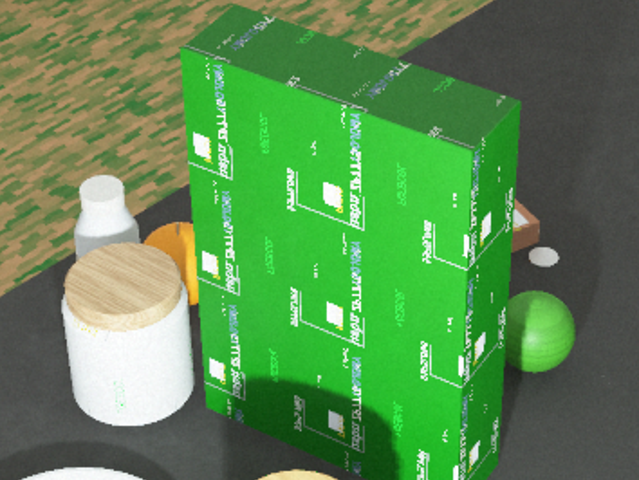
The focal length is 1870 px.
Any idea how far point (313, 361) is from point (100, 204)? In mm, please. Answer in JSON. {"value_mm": 192}
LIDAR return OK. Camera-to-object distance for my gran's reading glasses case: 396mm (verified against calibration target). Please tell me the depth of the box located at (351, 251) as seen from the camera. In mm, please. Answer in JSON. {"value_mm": 1124}
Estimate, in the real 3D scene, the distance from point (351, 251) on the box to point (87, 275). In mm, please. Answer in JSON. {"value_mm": 215}
